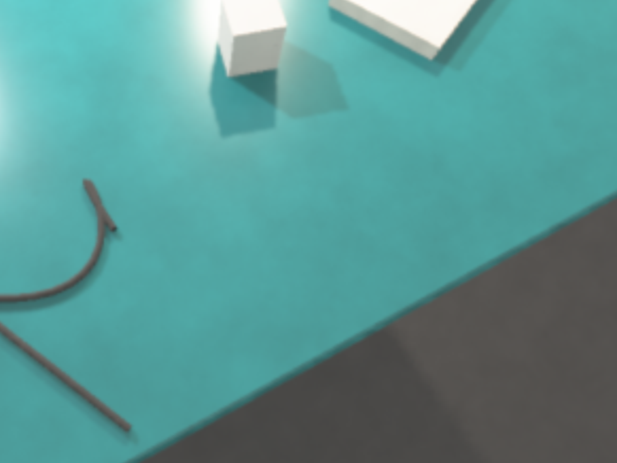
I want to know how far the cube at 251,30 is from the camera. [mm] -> The cube at 251,30 sits about 426 mm away.
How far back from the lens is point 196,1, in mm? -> I'd estimate 485 mm.
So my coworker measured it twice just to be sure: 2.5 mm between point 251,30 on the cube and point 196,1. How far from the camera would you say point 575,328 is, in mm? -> It's 1373 mm away.
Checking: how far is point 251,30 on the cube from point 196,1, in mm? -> I think there's been a mix-up: it looks like 91 mm, not 2.5 mm.
